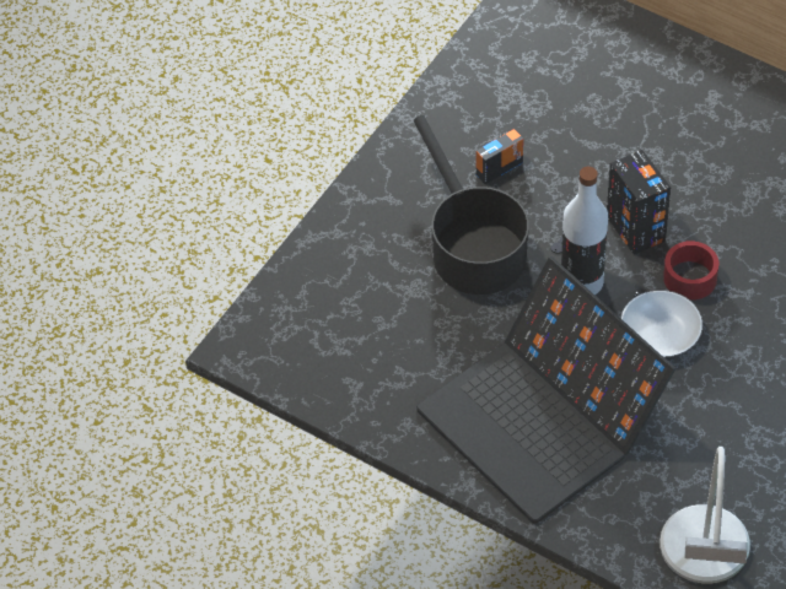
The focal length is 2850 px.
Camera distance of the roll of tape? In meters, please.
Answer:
5.03 meters
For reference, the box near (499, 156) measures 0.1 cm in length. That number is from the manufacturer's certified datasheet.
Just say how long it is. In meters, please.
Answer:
0.1 cm can't be right. It looks like about 0.1 meters.
